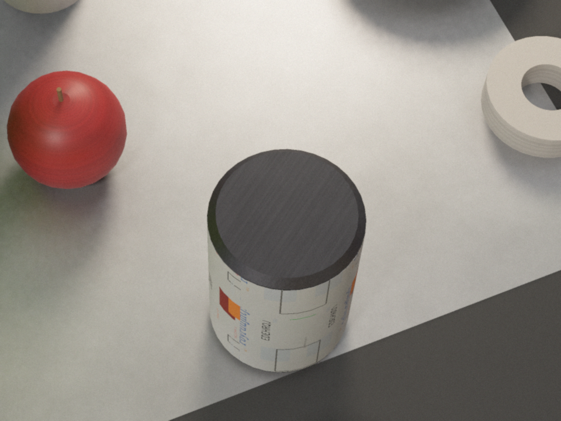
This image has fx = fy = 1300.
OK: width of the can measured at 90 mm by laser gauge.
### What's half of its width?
45 mm

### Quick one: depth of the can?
approximately 738 mm

